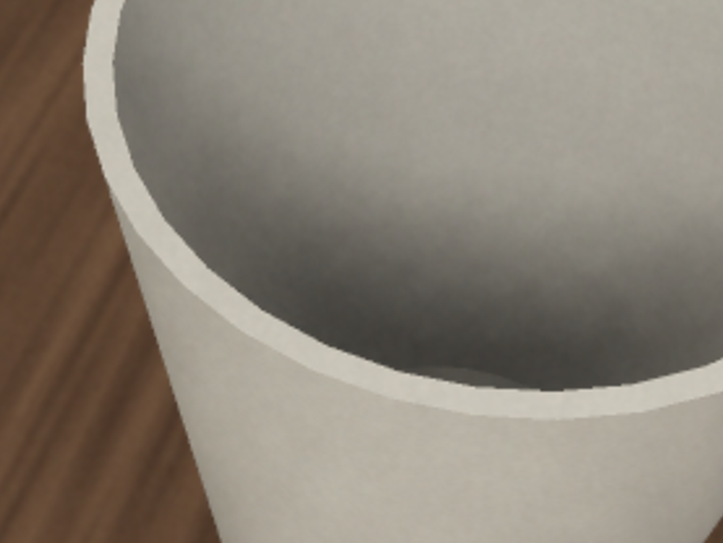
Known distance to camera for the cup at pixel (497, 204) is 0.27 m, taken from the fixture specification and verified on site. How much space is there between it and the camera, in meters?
0.27 m
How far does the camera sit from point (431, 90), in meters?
~0.256 m
